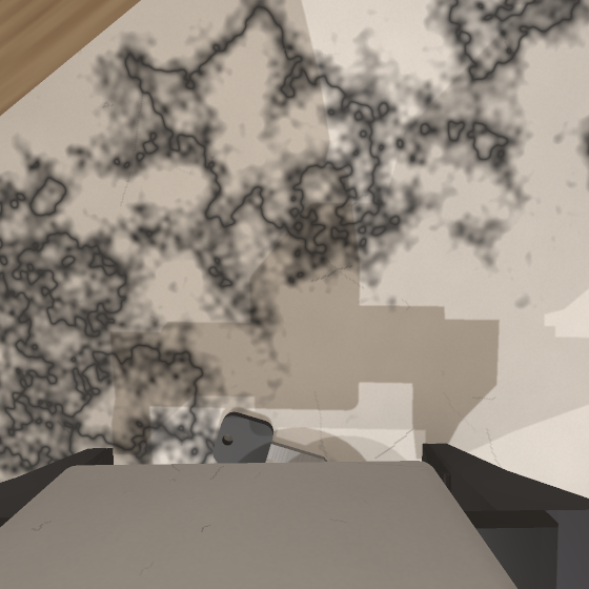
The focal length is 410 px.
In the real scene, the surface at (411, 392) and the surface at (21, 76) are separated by 17.5 cm, point to point.
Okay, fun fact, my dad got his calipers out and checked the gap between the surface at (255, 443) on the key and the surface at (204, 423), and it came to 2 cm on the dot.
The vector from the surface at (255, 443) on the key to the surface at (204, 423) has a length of 2 cm.
